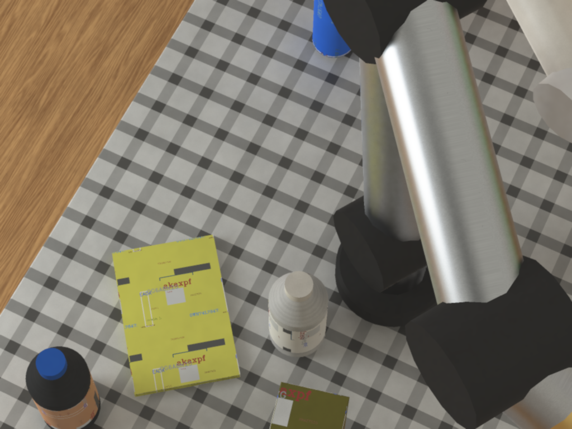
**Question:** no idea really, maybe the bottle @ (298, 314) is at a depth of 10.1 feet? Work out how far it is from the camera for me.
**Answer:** 4.8 feet

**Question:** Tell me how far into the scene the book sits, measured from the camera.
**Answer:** 5.2 feet

